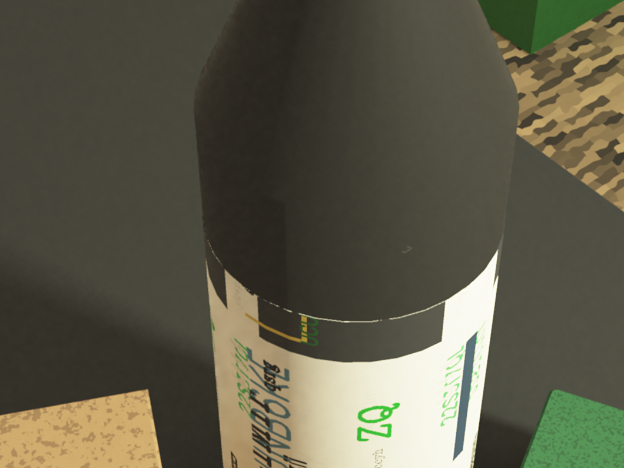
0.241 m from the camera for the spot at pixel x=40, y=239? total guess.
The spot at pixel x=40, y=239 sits 0.564 m from the camera.
